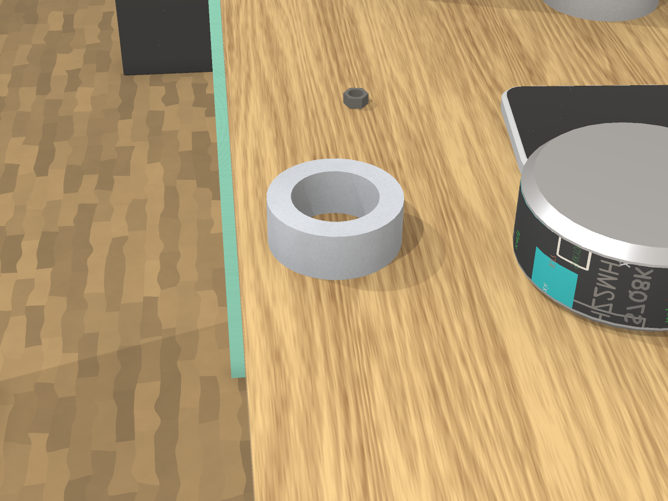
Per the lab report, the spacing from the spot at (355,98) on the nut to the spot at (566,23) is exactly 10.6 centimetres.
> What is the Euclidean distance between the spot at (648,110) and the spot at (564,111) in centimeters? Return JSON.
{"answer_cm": 2.8}
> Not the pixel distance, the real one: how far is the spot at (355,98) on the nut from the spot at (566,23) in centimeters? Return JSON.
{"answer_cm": 10.6}
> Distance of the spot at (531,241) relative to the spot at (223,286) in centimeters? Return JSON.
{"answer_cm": 118}
